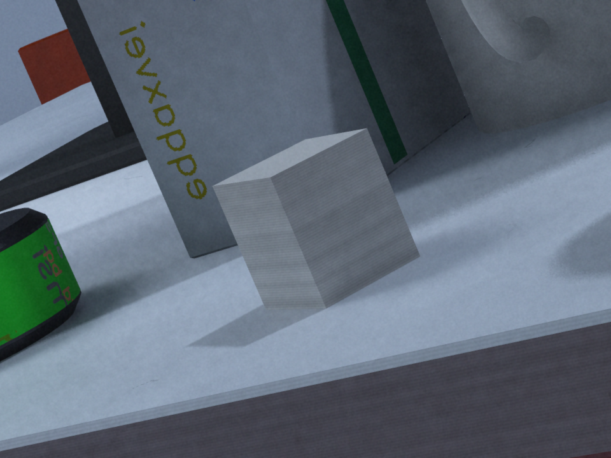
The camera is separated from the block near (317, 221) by 48.3 cm.
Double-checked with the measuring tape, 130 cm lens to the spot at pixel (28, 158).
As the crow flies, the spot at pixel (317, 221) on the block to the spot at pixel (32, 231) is 15.7 cm.
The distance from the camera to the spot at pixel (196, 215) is 63.7 cm.
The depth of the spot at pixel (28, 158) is 130 cm.
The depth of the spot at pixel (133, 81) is 63 cm.
